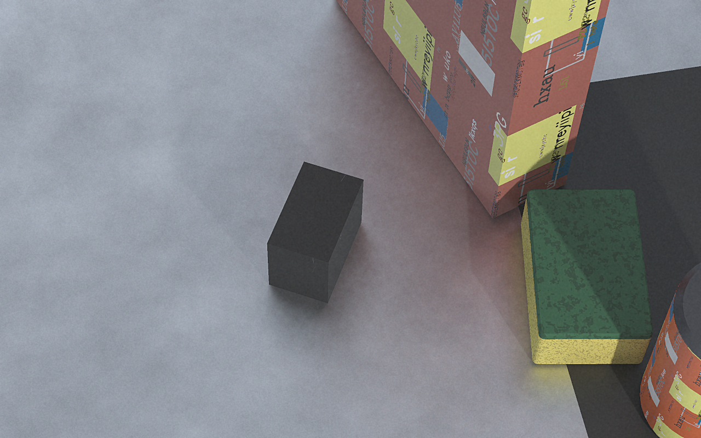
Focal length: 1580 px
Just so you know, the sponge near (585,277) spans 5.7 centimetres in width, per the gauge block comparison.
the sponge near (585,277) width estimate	5.7 centimetres
